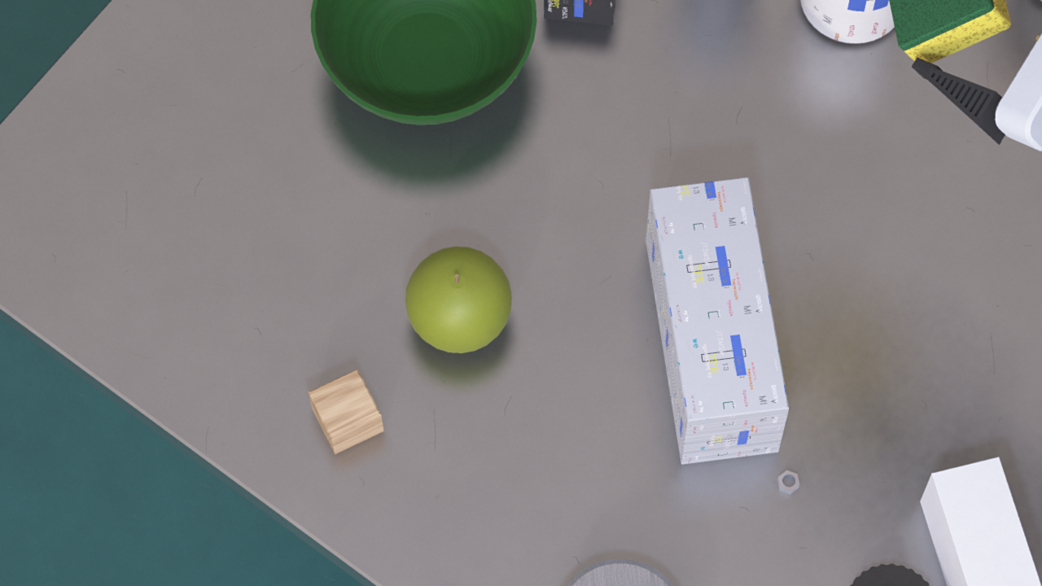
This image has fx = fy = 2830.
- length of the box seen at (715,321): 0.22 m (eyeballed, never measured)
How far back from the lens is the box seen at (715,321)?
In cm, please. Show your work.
Actual size ~ 18.0 cm
Endpoints: (695, 184), (738, 457)
Size in the image = sqrt((738 - 695)**2 + (457 - 184)**2) = 276 px
Depth = focal length * actual size / size in the image = 2830 * 18.0 / 276 = 184.6 cm
